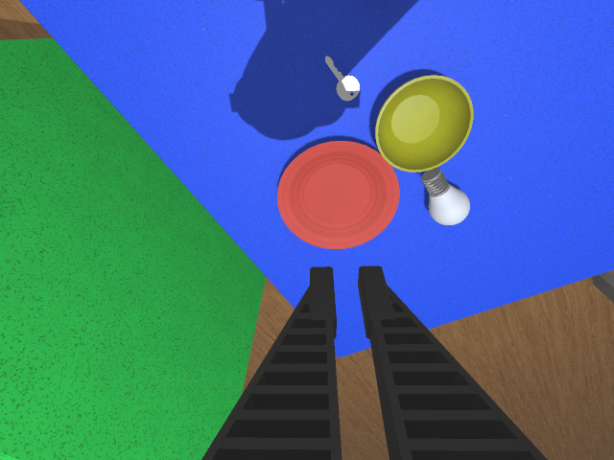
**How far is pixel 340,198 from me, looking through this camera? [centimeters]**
Somewhere near 42.1 cm.

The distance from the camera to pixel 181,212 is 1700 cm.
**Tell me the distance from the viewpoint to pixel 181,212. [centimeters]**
1700 cm can't be right. It looks like about 80.5 cm.

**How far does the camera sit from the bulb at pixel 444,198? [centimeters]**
Its depth is about 37.6 cm.

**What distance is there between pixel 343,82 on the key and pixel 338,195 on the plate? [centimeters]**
Around 14 cm.

